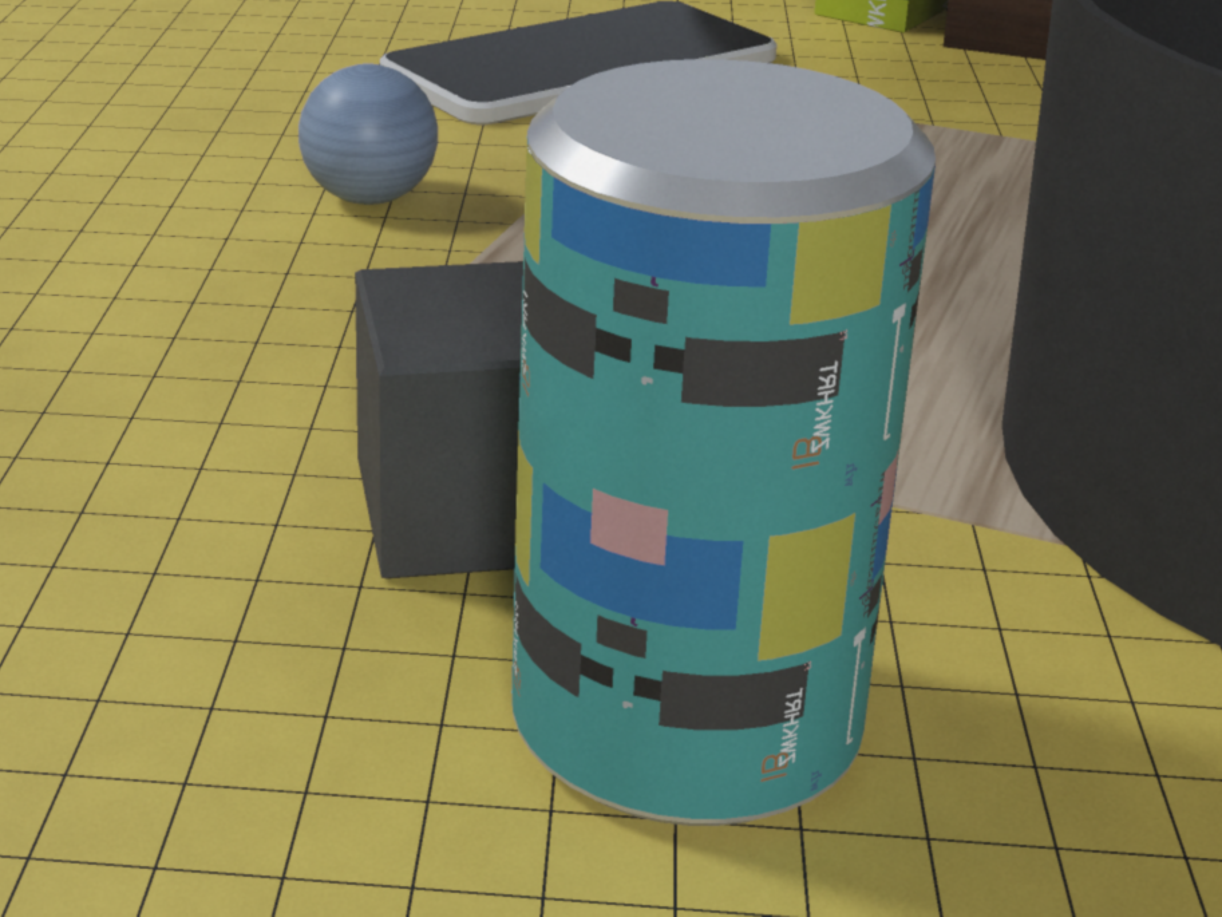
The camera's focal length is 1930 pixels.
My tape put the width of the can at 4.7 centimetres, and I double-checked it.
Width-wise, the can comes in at 4.7 centimetres.
